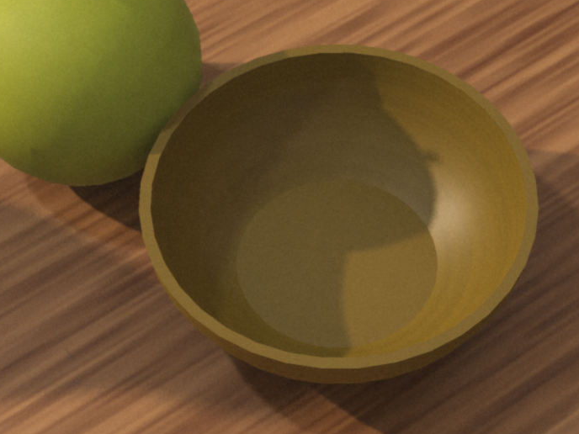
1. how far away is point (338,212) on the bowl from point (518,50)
~83 millimetres
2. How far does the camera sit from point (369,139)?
~455 millimetres
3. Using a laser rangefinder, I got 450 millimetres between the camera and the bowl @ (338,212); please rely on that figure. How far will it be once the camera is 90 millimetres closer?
360 millimetres
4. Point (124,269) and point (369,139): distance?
~78 millimetres
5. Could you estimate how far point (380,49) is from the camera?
~444 millimetres
